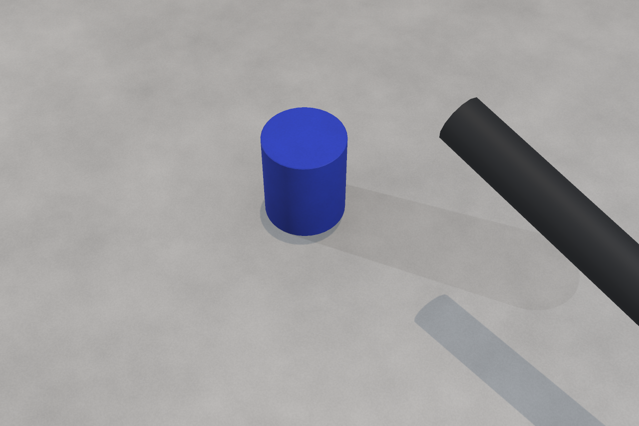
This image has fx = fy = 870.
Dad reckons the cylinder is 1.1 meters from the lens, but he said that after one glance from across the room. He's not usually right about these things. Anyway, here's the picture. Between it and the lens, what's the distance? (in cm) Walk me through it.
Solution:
Real span ~ 4.1 cm
Edges: (262, 171), (346, 171)
Span in pixels = 346 - 262 = 84 px
Distance from the camera = focal length * real span / span in pixels = 870 * 4.1 / 84 = 42.5 cm
